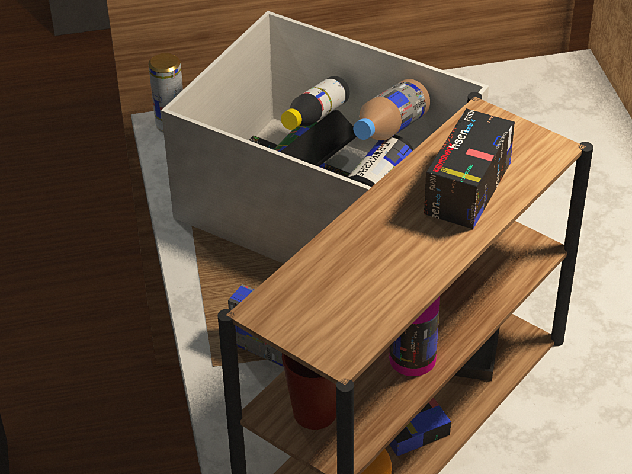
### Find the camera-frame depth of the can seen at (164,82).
Its depth is about 242cm.

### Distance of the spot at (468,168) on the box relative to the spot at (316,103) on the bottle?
Estimated: 57cm.

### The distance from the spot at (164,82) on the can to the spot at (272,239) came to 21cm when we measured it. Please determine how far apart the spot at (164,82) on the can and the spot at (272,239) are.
It's 21cm.

